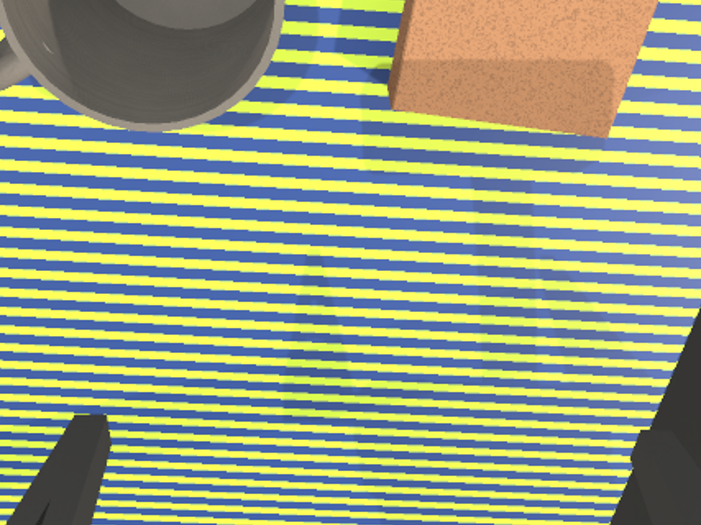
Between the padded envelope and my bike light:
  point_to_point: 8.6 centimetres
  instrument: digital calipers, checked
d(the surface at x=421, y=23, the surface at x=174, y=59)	10 centimetres
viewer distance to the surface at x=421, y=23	34.2 centimetres
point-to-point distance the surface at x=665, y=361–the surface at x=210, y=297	25.8 centimetres
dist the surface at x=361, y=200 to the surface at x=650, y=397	21.8 centimetres
